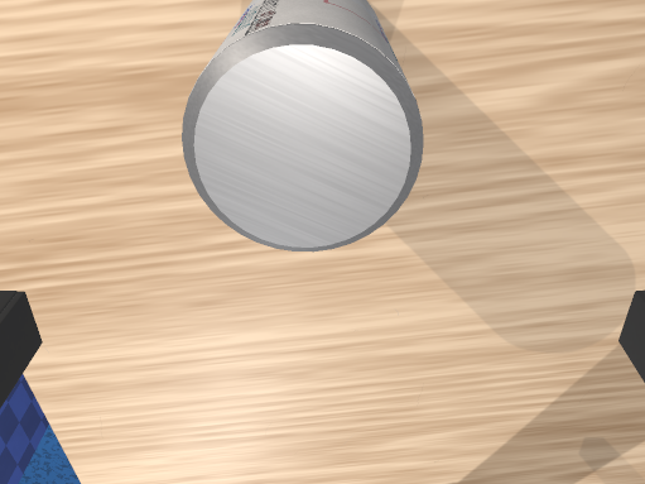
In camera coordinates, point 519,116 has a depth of 10.8 inches.
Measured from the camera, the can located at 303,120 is 5.9 inches away.
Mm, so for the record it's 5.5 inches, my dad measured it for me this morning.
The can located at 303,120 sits 5.5 inches from the camera.
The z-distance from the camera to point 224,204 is 6 inches.
